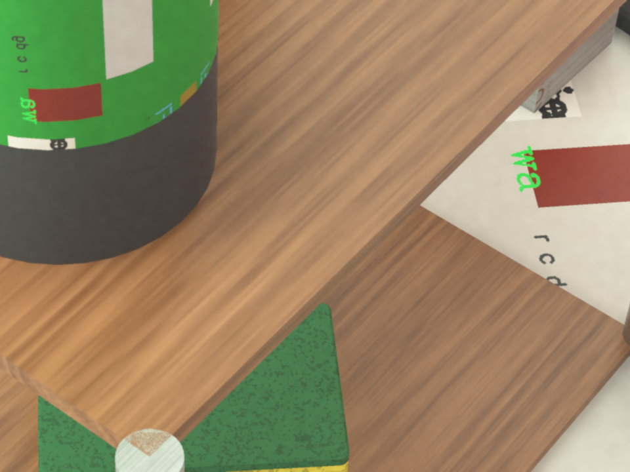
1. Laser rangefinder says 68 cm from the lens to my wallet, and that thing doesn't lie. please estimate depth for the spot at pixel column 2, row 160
Approximately 44.6 cm.
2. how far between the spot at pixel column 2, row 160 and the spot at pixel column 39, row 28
Roughly 4.4 cm in a straight line.
